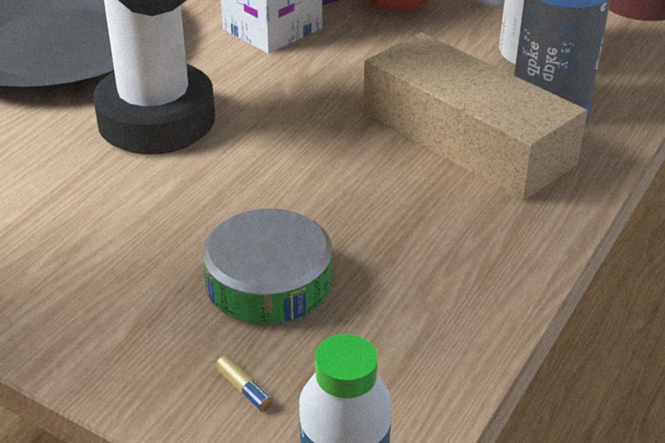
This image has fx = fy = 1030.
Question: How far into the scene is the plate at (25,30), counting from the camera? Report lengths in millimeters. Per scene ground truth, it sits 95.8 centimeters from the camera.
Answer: 958 mm

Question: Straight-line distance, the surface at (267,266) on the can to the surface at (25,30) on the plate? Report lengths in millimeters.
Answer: 446 mm

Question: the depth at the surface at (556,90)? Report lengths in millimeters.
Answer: 816 mm

